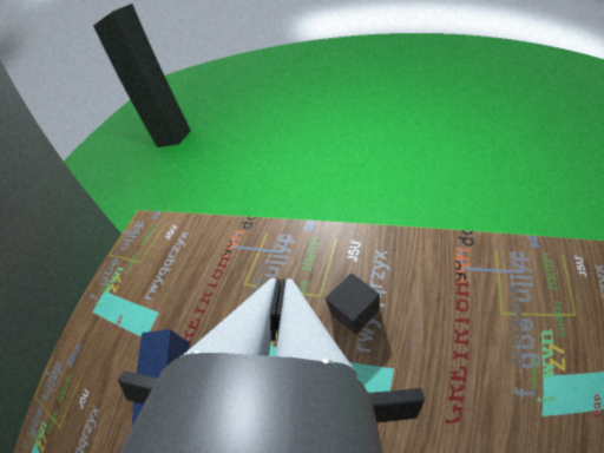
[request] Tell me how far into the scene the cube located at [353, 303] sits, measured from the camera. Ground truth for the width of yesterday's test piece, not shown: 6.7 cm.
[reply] 27.1 cm.
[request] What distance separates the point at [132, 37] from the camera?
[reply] 169 cm.
